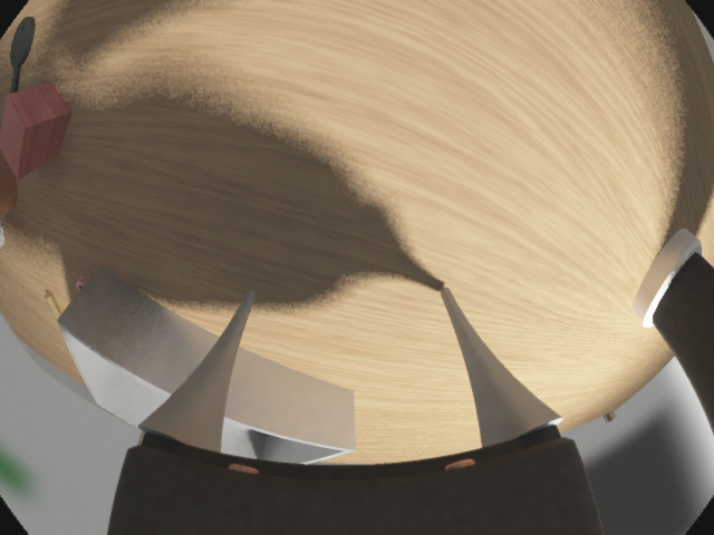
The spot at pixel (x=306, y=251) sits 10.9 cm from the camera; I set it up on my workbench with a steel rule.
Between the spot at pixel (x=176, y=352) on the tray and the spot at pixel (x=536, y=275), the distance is 20.3 cm.
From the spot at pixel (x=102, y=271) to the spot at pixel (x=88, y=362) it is 7.6 cm.
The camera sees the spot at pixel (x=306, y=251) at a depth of 10.9 cm.
